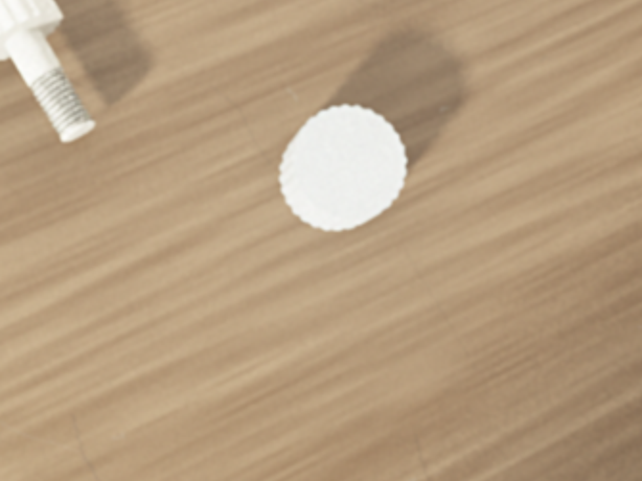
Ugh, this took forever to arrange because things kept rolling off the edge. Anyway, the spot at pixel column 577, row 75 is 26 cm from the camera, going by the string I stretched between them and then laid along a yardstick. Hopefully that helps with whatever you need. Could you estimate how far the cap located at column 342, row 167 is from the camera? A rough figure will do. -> The depth of the cap located at column 342, row 167 is 23 cm.
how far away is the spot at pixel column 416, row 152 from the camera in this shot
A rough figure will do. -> The camera is separated from the spot at pixel column 416, row 152 by 25 cm.
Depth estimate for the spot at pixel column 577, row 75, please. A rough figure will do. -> The camera is separated from the spot at pixel column 577, row 75 by 26 cm.
